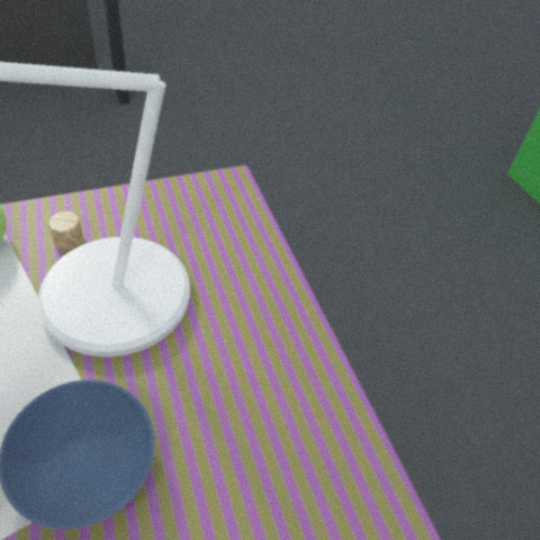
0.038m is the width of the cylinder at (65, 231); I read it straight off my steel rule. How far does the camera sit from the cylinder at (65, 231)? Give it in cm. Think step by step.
Real size = 3.8 cm (your figure)
Opposite edges: (52, 234), (80, 227)
Apparent size = sqrt((80 - 52)^2 + (234 - 227)^2) = 29 px
Focal length ≈ 530 px
Depth = focal length * real size / apparent size = 530 * 3.8 / 29 = 69.4 cm
